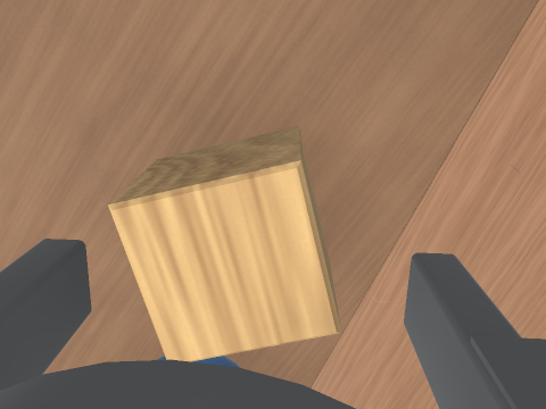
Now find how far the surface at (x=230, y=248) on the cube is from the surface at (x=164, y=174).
3.6 centimeters
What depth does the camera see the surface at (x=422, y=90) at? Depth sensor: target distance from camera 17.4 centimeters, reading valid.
17.4 centimeters
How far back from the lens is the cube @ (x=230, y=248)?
13.7 centimeters
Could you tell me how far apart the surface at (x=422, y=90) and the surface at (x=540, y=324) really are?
11.1 centimeters
